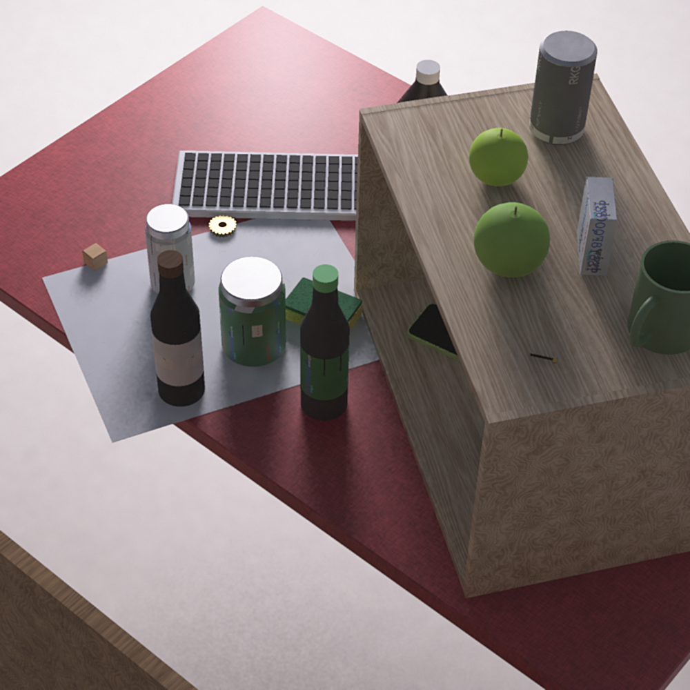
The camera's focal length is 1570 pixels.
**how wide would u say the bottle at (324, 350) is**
0.2 ft

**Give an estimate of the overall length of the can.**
0.4 ft

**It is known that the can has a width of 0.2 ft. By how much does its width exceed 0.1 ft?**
0.1 ft

